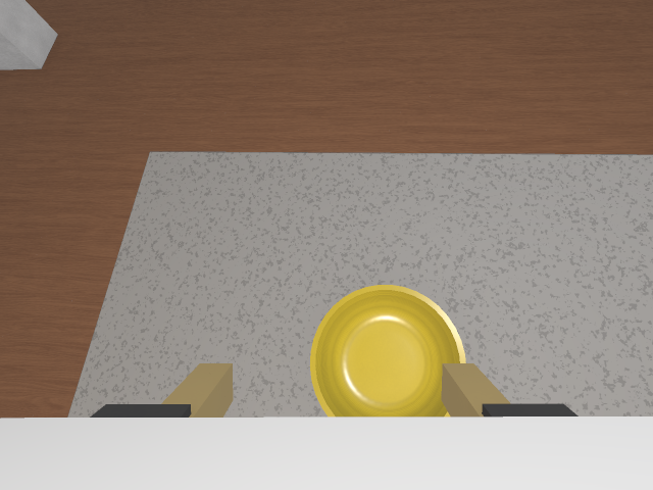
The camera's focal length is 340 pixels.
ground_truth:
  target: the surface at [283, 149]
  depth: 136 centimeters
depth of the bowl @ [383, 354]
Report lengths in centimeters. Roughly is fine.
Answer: 22 centimeters.
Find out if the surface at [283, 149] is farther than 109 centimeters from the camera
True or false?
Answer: True.
